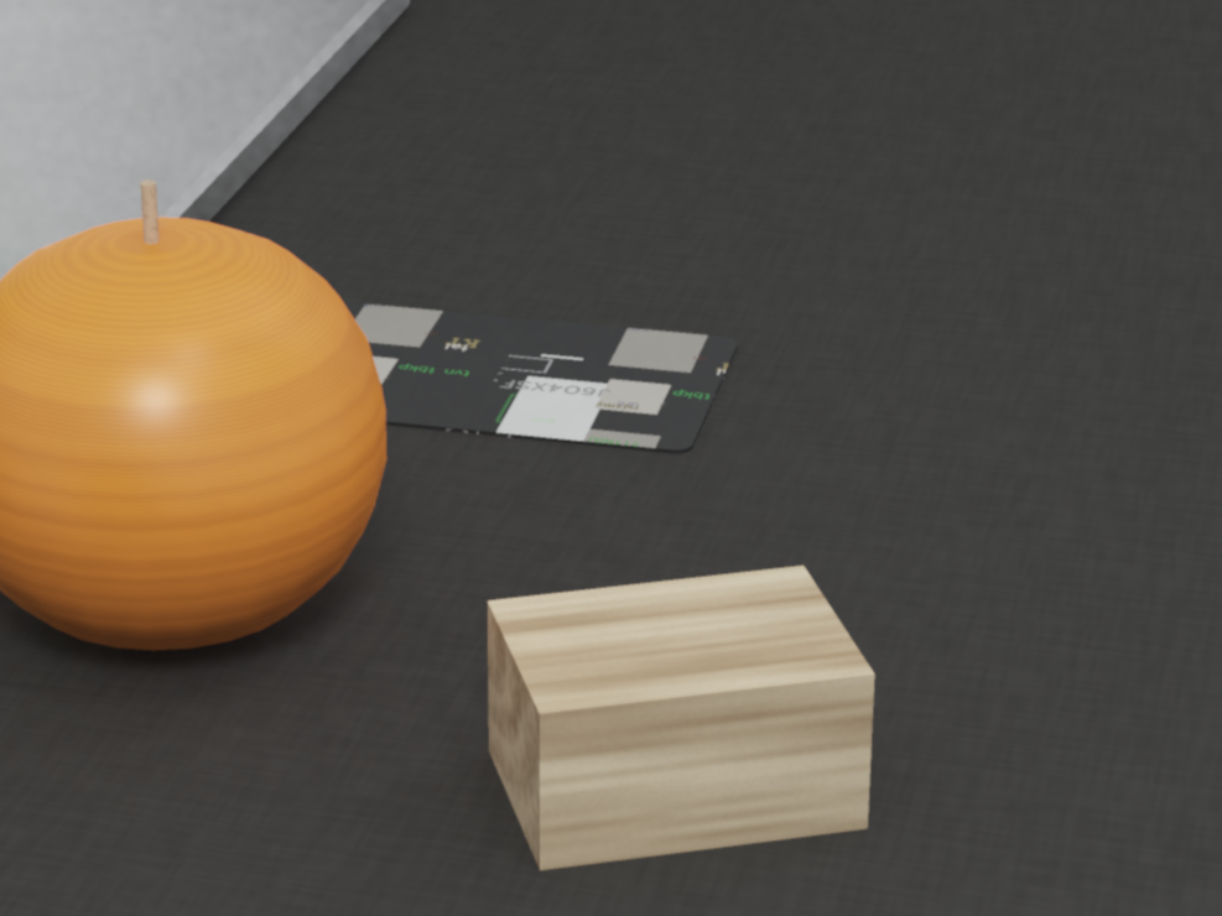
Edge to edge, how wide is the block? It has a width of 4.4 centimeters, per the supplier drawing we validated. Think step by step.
True size ~ 4.4 cm (from the question)
So the width is 4.4 cm.
